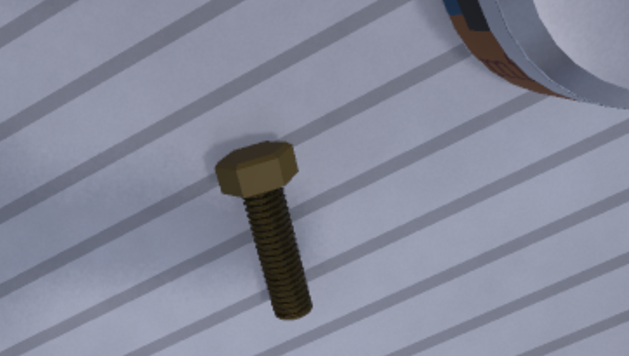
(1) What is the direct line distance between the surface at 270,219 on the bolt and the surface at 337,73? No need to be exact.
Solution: ~4 centimeters
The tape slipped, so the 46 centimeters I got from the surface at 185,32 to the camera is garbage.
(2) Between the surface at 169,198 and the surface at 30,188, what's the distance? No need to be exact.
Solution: ~4 centimeters
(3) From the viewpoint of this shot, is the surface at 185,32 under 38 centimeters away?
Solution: yes
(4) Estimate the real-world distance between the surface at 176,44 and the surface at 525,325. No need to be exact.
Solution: ~14 centimeters
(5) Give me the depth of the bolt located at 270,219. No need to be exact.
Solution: ~15 centimeters
